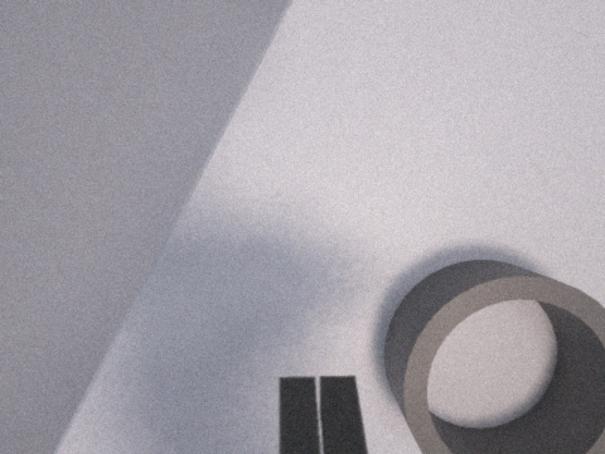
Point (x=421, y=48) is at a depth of 259 millimetres.
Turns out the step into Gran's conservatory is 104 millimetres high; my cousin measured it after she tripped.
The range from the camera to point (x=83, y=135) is 1017 millimetres.
